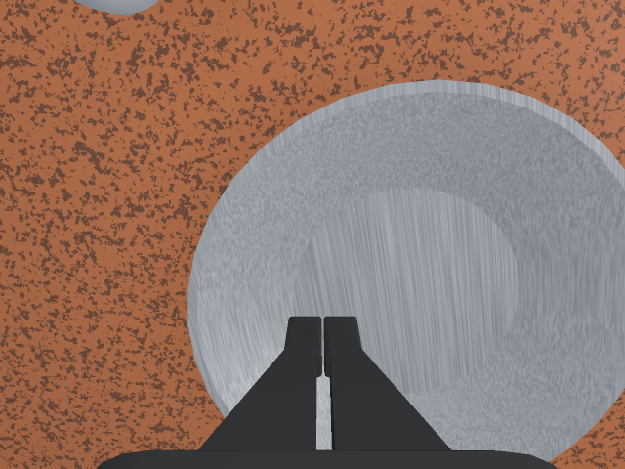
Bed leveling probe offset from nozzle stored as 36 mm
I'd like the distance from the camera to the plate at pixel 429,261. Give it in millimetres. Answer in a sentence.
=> The camera is 142 mm from the plate at pixel 429,261.
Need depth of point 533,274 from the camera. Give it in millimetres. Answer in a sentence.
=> The depth is 140 mm.
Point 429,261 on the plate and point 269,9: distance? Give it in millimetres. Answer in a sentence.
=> They're about 99 mm apart.
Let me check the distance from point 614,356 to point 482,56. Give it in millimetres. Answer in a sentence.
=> That's roughly 109 mm.
